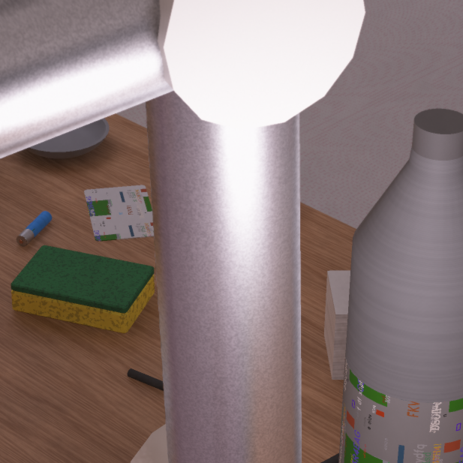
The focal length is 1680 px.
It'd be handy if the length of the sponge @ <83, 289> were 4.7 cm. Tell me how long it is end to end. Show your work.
Distance ~ 130.2 cm
Edges: (17, 275), (147, 301)
Span in pixels = sqrt((147 - 17)**2 + (301 - 275)**2) = 133 px
Physical span = distance * span in pixels / focal length = 130.2 * 133 / 1680 = 10.3 cm
